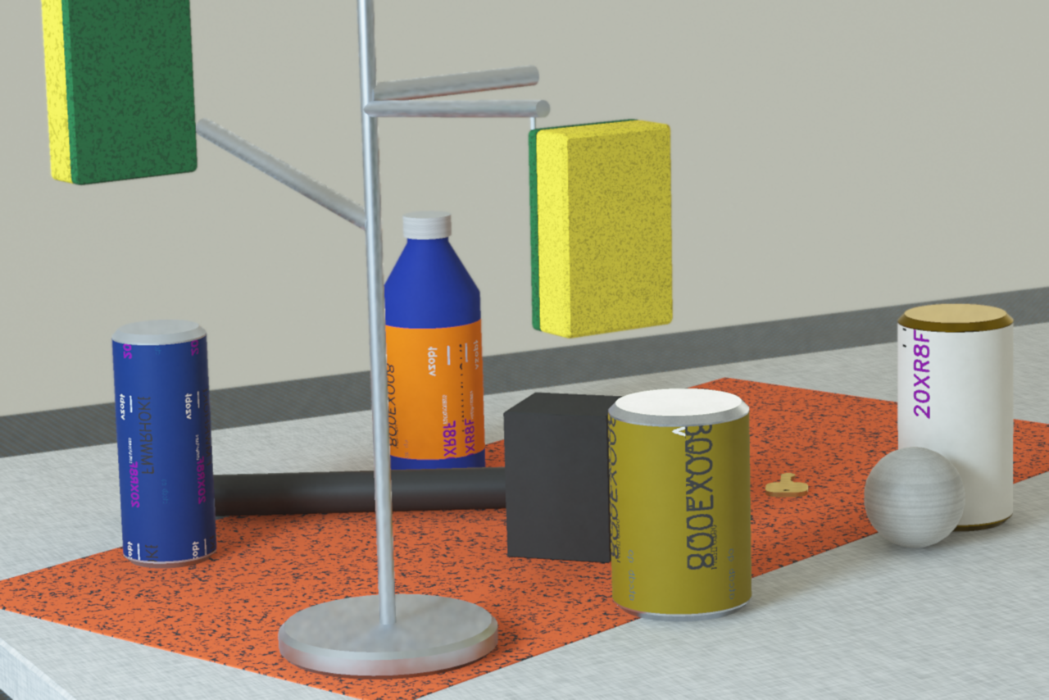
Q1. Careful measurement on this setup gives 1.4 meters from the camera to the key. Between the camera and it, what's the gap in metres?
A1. 1.4

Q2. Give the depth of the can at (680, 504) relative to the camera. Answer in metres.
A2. 1.2

